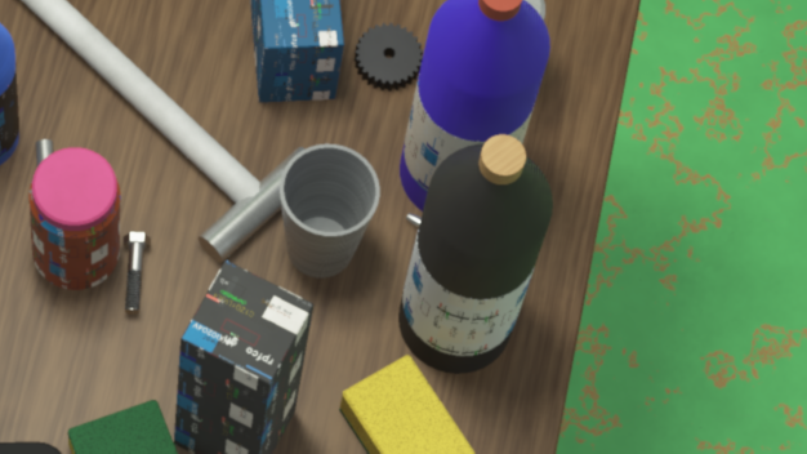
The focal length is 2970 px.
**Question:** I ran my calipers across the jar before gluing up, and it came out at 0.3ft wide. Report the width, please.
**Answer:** 0.3ft

